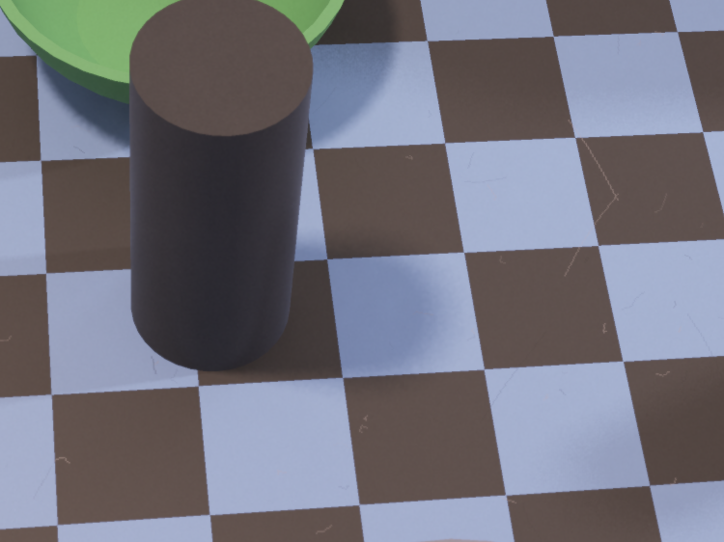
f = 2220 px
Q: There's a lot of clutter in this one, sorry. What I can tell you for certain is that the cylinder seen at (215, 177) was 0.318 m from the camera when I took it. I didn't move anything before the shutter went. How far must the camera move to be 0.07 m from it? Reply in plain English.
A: Going by the figure you gave, it's 0.248 m.
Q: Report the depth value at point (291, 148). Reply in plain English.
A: Point (291, 148) is at a depth of 0.321 m.
